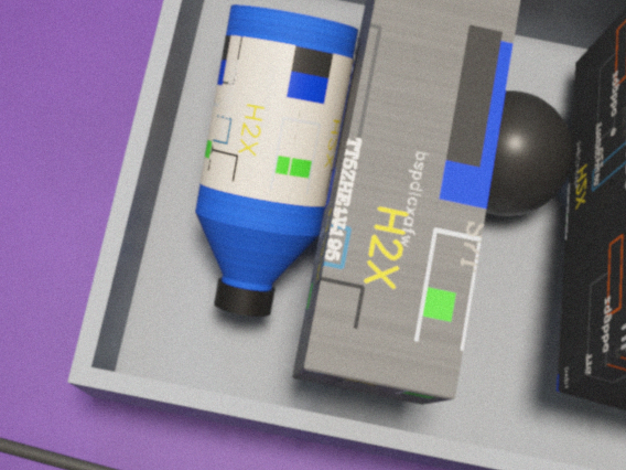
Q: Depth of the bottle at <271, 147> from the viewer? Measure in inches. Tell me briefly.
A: I'd estimate 20.1 inches.
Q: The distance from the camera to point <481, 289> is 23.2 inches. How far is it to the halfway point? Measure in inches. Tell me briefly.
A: That comes to 11.6 inches.
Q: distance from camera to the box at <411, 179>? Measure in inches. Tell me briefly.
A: The depth is 18.8 inches.
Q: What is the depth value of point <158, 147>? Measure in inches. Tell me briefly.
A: The depth is 22.2 inches.
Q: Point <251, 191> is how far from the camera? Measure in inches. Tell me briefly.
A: 20.2 inches from the camera.
